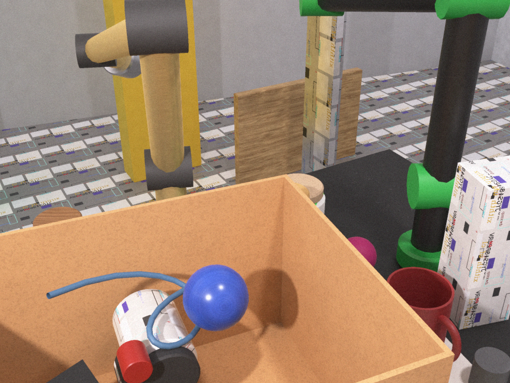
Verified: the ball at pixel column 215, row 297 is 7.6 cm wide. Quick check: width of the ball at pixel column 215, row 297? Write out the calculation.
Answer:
Actual size ≈ 7.6 cm, as given
So the width is 7.6 cm.
